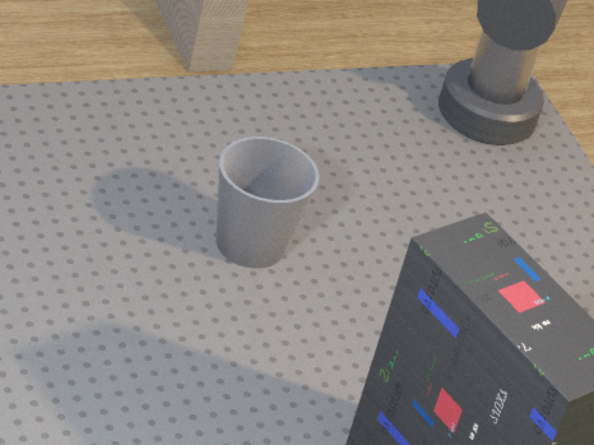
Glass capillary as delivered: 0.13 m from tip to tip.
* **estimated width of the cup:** 0.07 m
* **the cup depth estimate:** 1.58 m
